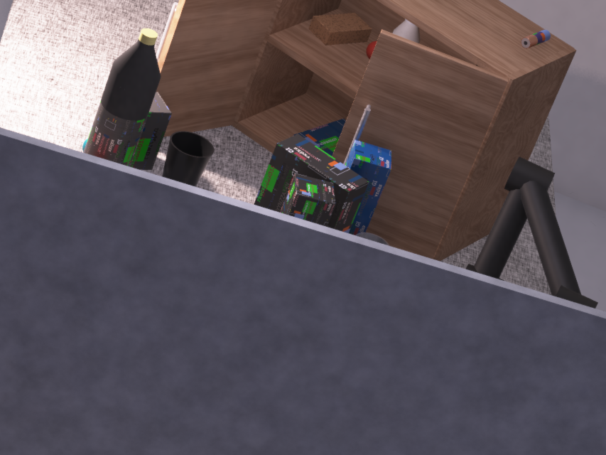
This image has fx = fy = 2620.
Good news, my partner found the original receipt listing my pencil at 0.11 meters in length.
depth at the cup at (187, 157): 4.7 meters
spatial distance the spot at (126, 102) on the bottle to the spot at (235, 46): 0.4 meters
